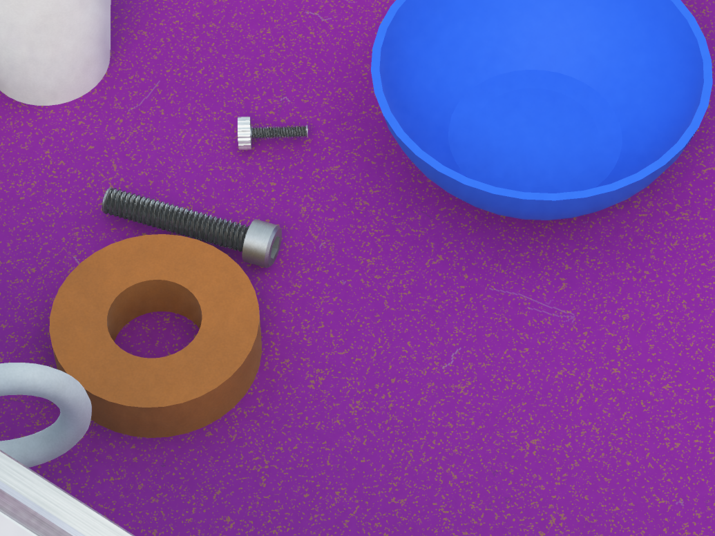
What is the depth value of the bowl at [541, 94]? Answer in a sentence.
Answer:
The z-distance from the camera to the bowl at [541, 94] is 811mm.
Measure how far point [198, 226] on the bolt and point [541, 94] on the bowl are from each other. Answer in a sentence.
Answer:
The vector from point [198, 226] on the bolt to point [541, 94] on the bowl has a length of 140mm.
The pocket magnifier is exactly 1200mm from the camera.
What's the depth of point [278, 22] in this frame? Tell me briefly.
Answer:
The camera is separated from point [278, 22] by 838mm.
